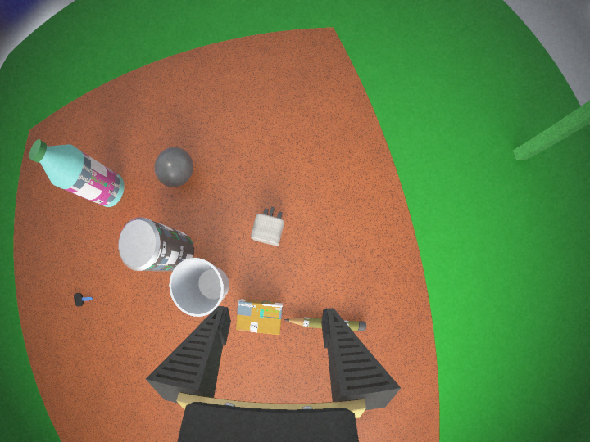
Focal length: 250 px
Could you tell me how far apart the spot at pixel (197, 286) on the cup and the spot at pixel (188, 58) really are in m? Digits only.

0.5

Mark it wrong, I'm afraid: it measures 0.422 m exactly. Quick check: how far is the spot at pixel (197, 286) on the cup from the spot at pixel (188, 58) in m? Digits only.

0.422

